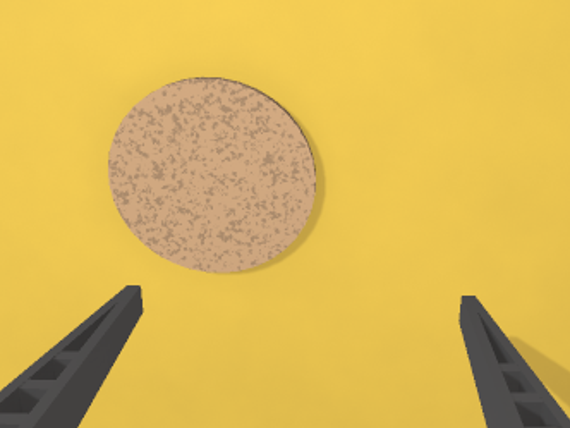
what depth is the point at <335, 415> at 302 mm
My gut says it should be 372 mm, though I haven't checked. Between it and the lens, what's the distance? 302 mm
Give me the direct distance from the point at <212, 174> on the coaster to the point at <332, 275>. 73 mm
